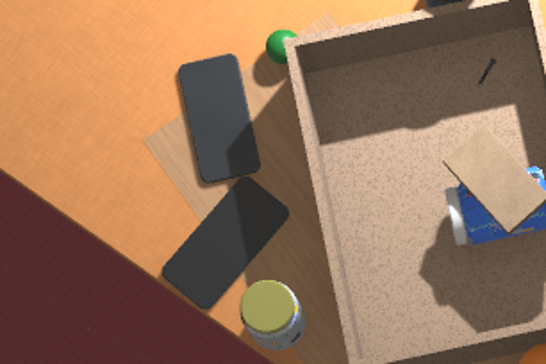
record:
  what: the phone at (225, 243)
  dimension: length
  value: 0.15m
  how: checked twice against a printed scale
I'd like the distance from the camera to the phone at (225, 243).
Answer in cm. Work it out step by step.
Real size = 15.0 cm (given)
Endpoints: (183, 291), (268, 193)
Apparent size = sqrt((268 - 183)^2 + (291 - 193)^2) = 130 px
Focal length: about 2630 px
Distance from the camera = focal length * real size / apparent size = 2630 * 15.0 / 130 = 303.5 cm
